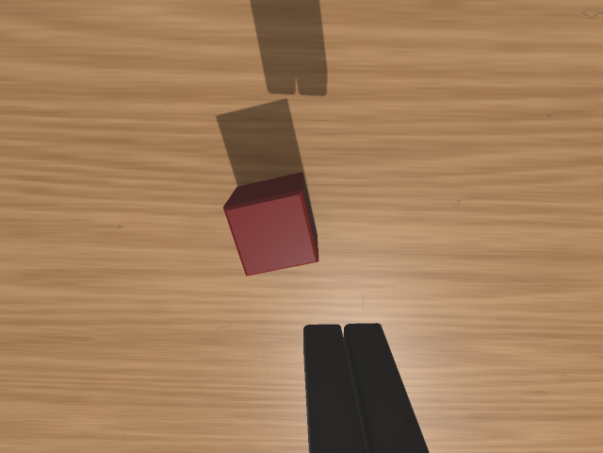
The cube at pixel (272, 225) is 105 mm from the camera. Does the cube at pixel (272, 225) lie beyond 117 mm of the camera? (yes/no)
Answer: No.
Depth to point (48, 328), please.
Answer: 152 mm.
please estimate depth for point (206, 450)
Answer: 180 mm.
